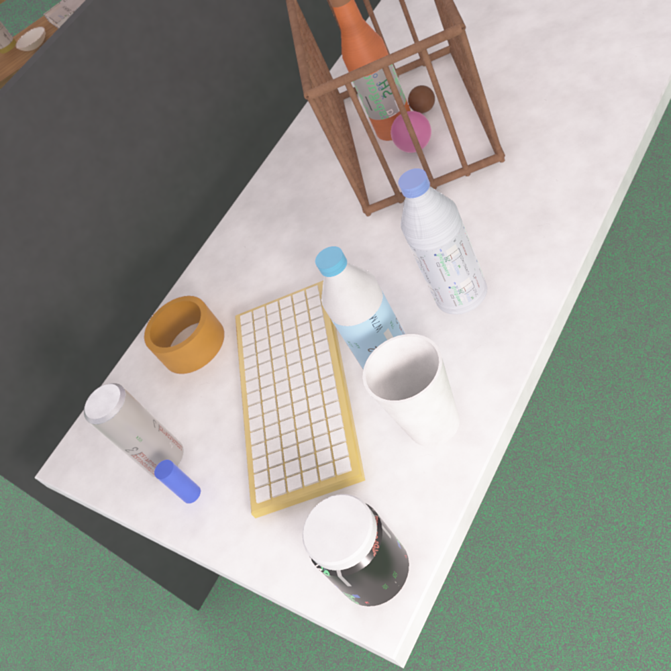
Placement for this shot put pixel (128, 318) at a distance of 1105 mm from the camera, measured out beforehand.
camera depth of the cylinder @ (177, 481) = 761 mm
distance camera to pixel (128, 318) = 1105 mm
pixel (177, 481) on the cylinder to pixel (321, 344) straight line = 195 mm
